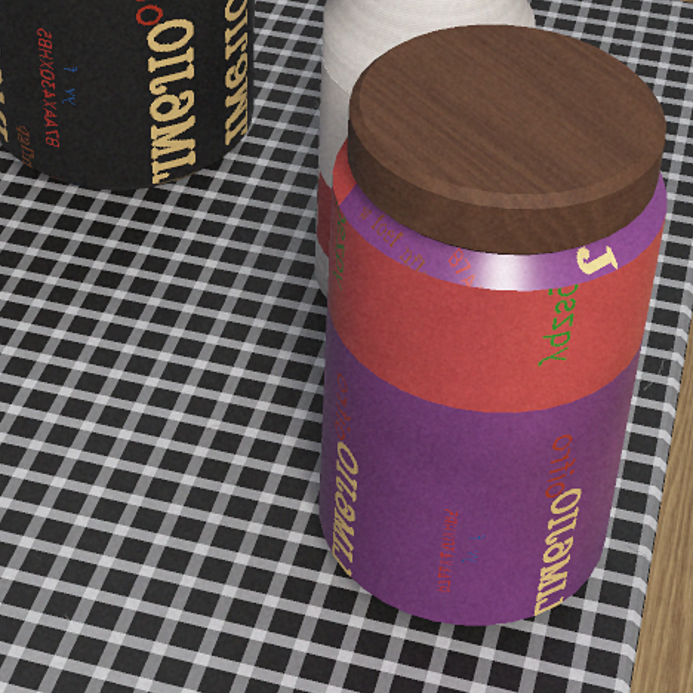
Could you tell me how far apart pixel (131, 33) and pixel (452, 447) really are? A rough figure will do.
about 7 inches

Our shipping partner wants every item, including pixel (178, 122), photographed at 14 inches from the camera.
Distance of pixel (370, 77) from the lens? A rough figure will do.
about 15 inches

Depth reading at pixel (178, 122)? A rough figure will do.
about 21 inches

